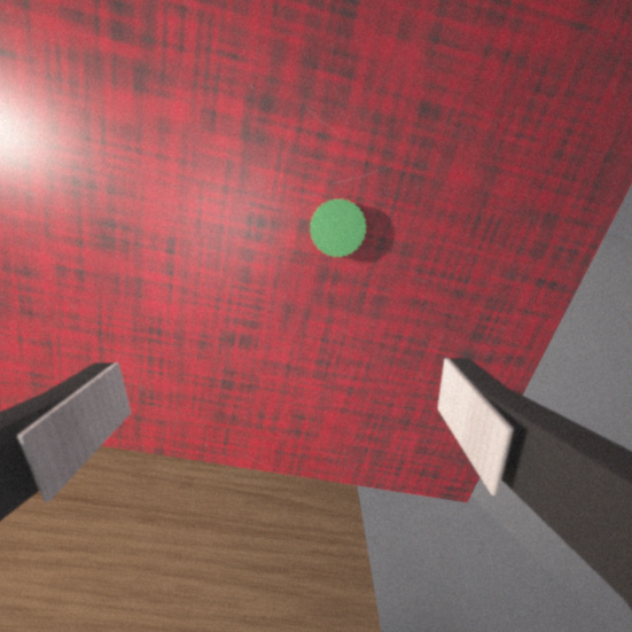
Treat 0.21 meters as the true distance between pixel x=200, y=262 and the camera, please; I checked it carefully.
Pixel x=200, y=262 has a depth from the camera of 0.21 meters.
